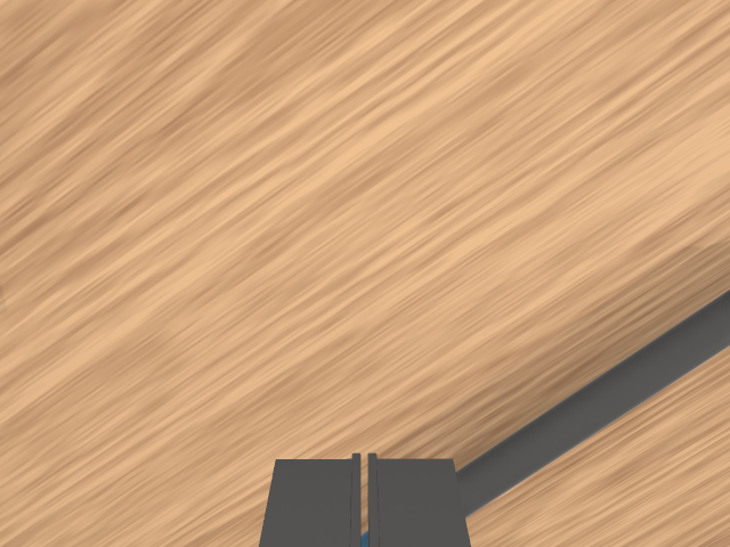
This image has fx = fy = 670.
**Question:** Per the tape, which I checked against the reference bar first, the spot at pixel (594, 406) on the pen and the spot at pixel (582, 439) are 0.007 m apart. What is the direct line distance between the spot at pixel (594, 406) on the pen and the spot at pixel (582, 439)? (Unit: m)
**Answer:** 0.007 m

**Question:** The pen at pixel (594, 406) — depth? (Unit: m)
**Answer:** 0.125 m

